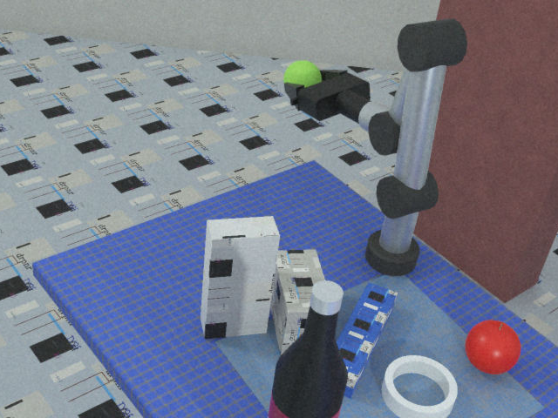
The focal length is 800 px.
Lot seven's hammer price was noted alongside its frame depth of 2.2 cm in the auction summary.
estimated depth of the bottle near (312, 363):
78.7 cm.
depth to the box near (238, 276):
103.8 cm.
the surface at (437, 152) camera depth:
252.3 cm.
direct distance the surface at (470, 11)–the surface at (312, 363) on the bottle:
170.5 cm.
